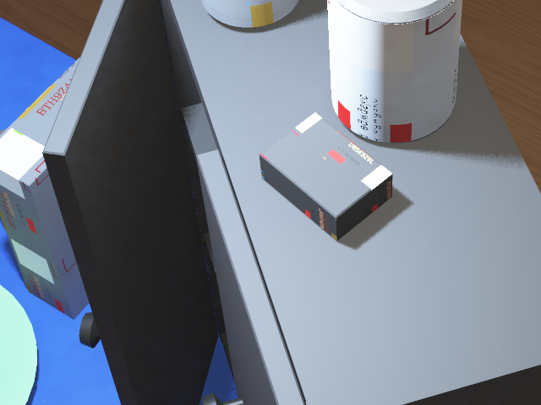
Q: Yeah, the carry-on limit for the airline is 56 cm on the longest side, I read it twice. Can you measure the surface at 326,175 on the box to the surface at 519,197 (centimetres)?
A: 11.1 cm
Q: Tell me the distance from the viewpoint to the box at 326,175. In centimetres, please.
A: 78.7 cm
